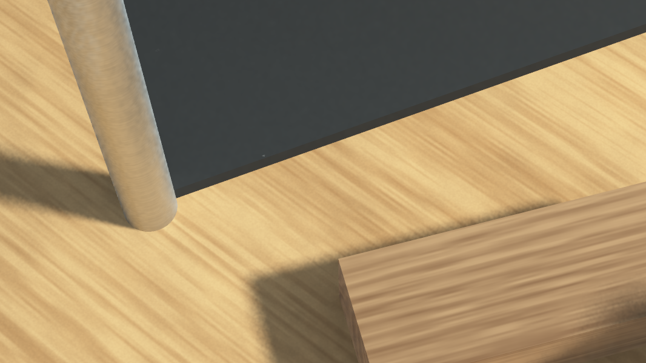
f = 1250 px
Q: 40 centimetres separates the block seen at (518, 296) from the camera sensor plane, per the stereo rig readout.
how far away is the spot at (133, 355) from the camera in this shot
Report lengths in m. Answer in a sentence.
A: That's 0.426 meters.
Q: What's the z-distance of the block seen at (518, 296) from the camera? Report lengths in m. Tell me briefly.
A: From what you told me, 0.4 meters.
